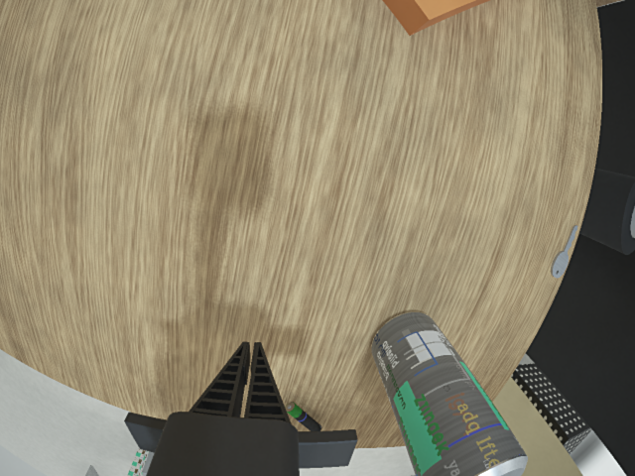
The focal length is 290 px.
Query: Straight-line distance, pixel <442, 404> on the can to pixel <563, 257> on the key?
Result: approx. 0.2 m
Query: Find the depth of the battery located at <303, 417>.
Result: approx. 0.21 m
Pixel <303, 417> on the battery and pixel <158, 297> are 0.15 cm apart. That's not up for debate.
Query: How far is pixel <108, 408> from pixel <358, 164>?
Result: approx. 2.04 m
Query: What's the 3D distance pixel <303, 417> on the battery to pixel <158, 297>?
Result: I think there's been a mix-up: it looks like 0.15 m, not 0.15 cm.
